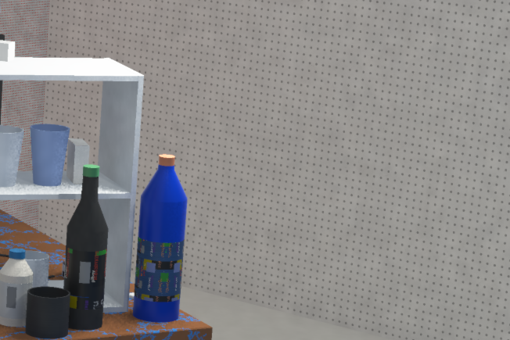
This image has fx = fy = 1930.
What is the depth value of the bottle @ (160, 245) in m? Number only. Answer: 3.6
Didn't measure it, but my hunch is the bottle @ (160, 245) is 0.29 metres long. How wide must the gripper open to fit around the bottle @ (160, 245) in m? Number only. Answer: 0.09
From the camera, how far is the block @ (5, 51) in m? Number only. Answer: 3.63
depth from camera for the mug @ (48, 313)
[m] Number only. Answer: 3.47
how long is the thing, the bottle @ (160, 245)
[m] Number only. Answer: 0.31
